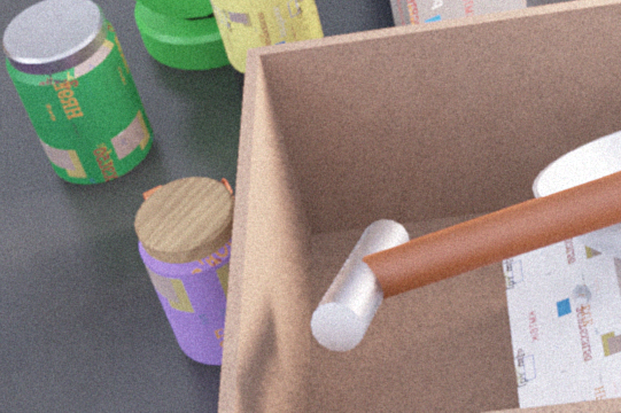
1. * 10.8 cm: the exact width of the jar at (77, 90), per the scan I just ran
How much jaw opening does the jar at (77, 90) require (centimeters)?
The jar at (77, 90) measures 10.8 cm across.
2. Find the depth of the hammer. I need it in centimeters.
The depth of the hammer is 91.6 cm.
